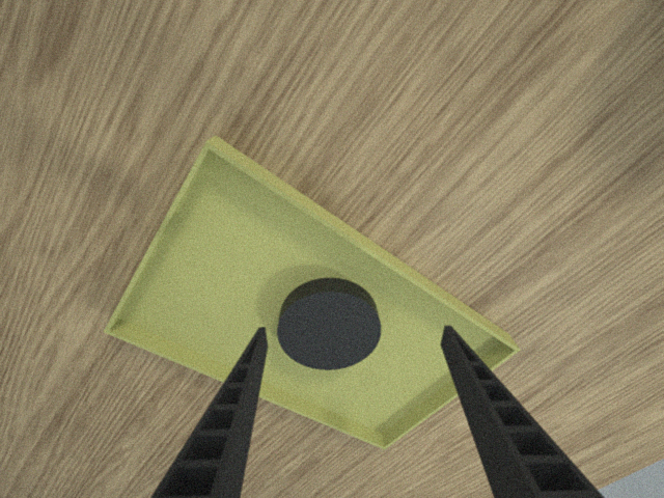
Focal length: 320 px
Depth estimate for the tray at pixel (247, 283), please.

Seen from the camera, the tray at pixel (247, 283) lies at a depth of 17.4 cm.

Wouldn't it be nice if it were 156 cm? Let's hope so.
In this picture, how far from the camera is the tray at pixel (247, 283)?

The tray at pixel (247, 283) sits 17.4 cm from the camera.

